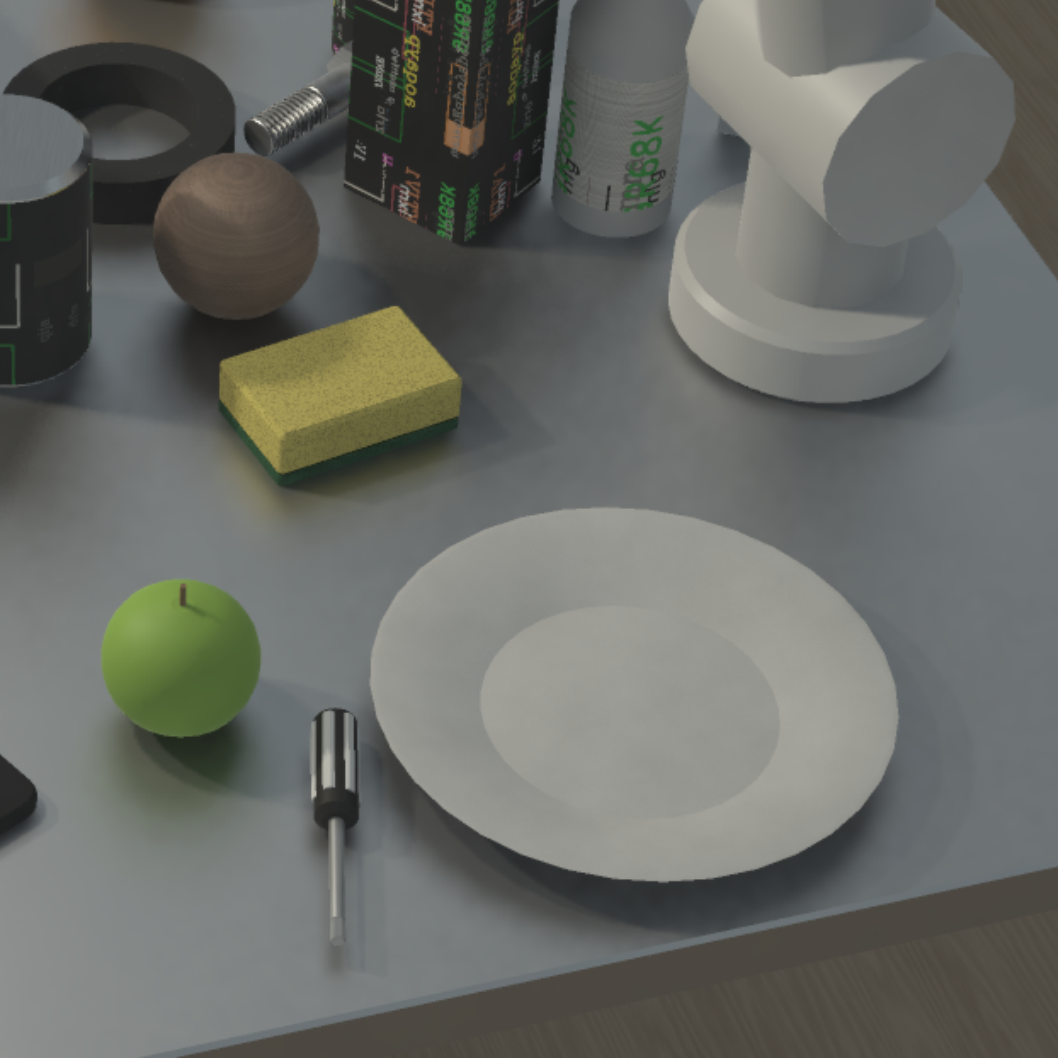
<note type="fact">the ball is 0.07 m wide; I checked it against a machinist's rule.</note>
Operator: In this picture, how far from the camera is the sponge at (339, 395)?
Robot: 1.57 m.
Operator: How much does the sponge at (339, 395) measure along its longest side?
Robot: 0.09 m.
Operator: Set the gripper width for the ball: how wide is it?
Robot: 0.07 m.
